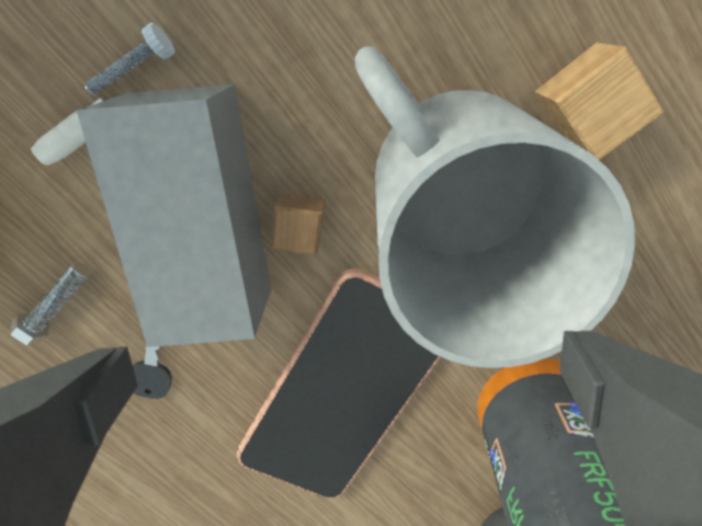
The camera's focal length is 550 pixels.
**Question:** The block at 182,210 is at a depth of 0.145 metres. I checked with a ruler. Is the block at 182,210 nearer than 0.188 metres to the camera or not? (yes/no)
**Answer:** Yes

